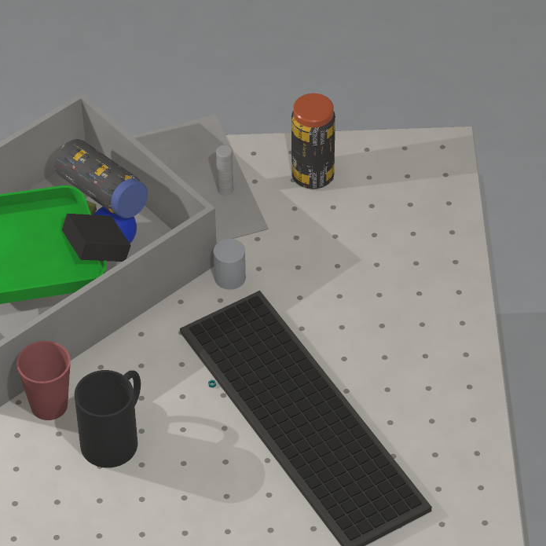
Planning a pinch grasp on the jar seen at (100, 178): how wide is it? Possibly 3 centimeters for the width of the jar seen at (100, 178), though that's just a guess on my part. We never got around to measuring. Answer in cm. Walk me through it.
Depth ≈ 344.8 cm
Endpoints: (88, 196), (113, 161)
Span in the image = √((113 − 88)² + (196 − 161)²) = 43 px
Focal length ≈ 2440 px
Physical span = depth × span in the image / focal length = 344.8 × 43 / 2440 = 6.1 cm
